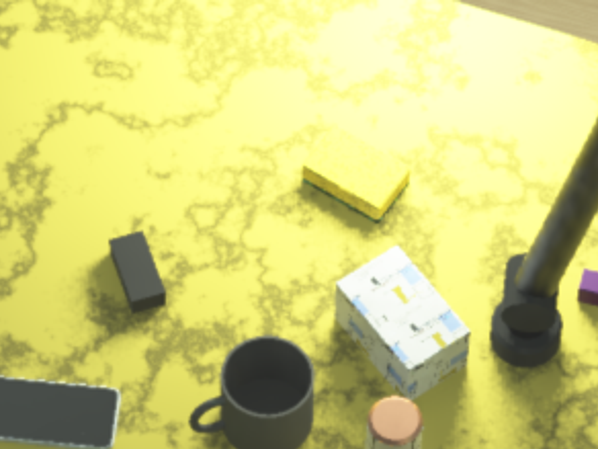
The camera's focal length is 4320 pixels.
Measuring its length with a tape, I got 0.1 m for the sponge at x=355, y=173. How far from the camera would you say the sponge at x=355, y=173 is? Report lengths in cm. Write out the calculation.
Real size ≈ 10.0 cm, as given
Edge pixels: (313, 149), (399, 198)
Apparent size = sqrt((399 - 313)^2 + (198 - 149)^2) = 99 px
Distance from the camera = focal length * real size / apparent size = 4320 * 10.0 / 99 = 436.4 cm
